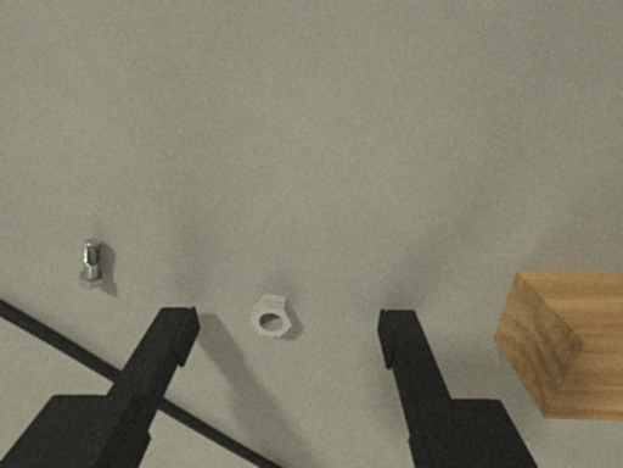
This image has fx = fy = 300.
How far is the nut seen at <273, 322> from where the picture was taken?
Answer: 14 cm.
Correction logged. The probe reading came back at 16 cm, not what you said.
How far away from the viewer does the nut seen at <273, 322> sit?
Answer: 16 cm.
